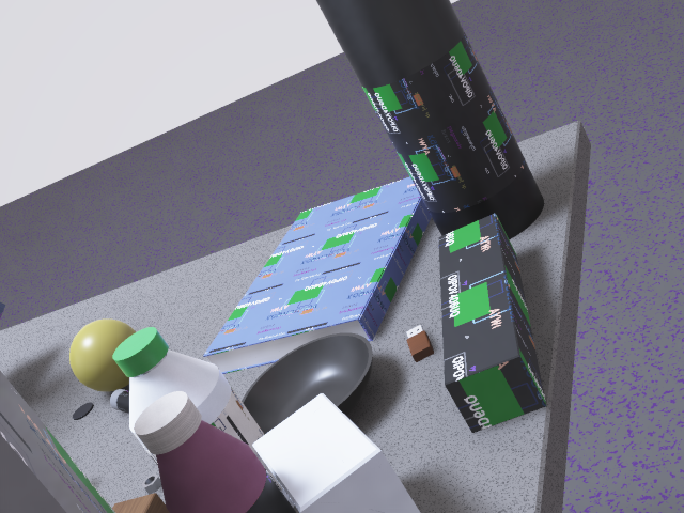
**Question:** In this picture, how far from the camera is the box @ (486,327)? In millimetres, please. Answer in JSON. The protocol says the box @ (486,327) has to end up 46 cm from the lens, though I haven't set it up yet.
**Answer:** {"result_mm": 574}

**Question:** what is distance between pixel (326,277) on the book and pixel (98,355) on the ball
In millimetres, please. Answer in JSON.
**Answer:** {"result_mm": 216}

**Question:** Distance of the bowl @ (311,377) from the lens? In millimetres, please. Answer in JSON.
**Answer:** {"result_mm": 697}

